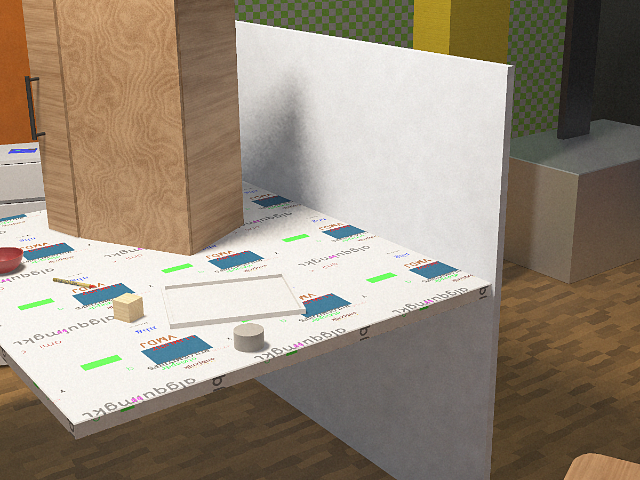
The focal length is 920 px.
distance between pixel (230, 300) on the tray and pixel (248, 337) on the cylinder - 0.2 m.
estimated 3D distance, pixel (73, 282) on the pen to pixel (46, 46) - 0.6 m.
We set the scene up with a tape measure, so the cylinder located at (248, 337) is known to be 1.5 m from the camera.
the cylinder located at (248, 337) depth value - 1.5 m.
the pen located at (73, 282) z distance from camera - 1.8 m.
